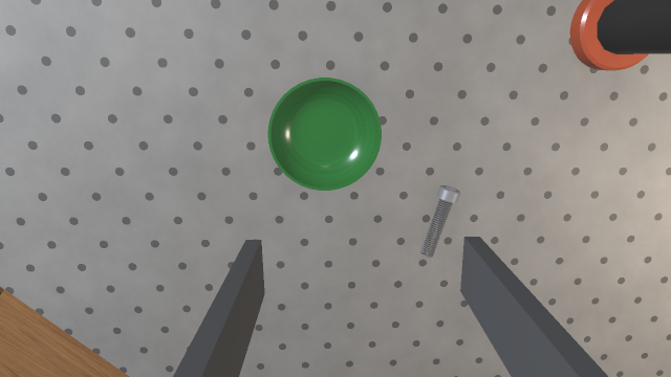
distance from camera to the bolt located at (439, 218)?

roughly 48.1 centimetres

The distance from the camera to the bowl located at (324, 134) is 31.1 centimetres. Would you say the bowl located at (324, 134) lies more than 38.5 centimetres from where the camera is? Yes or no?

no

